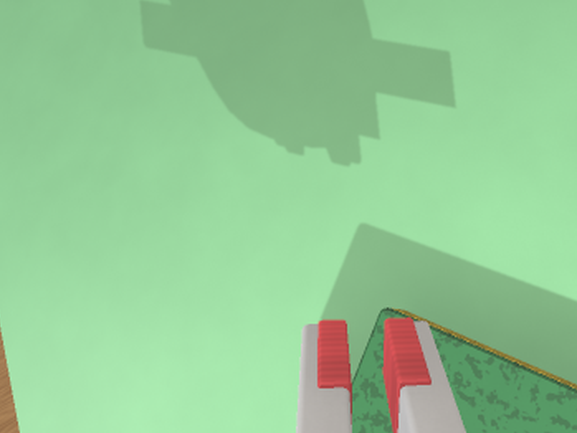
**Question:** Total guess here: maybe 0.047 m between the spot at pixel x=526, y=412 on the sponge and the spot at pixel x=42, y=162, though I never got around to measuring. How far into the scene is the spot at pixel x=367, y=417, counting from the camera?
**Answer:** 0.169 m

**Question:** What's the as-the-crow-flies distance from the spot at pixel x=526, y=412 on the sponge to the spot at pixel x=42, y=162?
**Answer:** 0.322 m

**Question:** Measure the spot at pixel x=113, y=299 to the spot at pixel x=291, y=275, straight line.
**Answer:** 0.114 m

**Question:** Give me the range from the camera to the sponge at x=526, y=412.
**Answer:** 0.147 m

